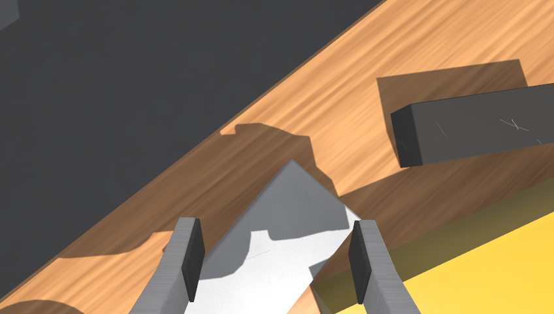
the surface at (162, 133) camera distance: 38.5 inches
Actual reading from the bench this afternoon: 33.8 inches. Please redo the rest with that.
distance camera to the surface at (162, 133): 33.8 inches
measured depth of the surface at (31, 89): 32.8 inches
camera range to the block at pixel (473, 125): 5.8 inches
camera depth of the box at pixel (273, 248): 5.2 inches
